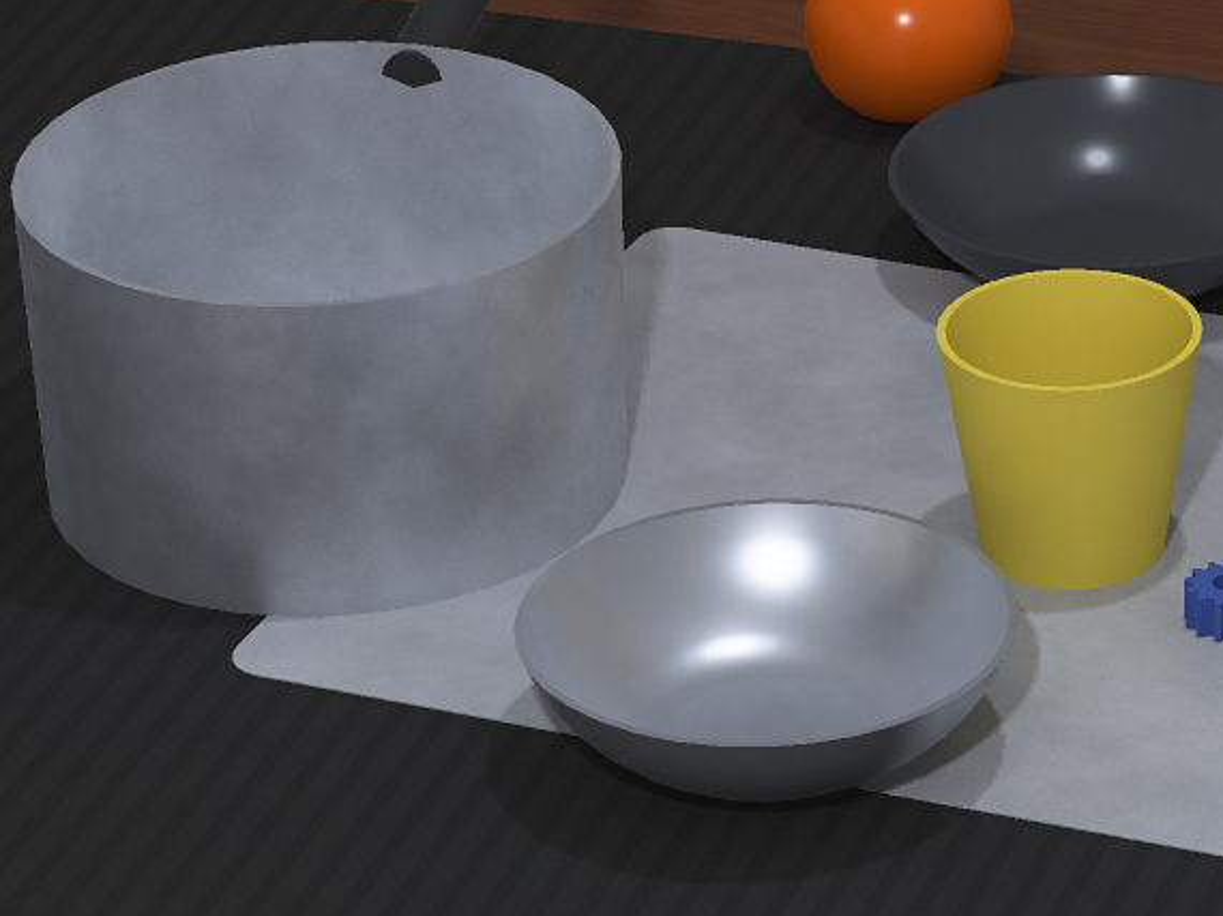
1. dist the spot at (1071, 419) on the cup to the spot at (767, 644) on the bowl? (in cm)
12 cm
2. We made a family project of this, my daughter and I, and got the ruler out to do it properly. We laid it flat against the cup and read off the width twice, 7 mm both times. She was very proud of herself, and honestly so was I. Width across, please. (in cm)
Roughly 7 cm. The 7 mm figure must have the wrong number or unit.
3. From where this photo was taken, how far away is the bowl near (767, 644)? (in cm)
238 cm
